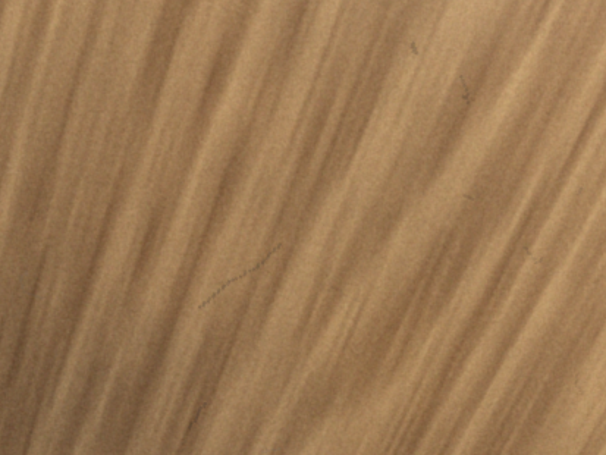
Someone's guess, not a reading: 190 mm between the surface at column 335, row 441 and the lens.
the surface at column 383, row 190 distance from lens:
129 mm
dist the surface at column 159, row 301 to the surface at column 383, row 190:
57 mm
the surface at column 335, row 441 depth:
143 mm
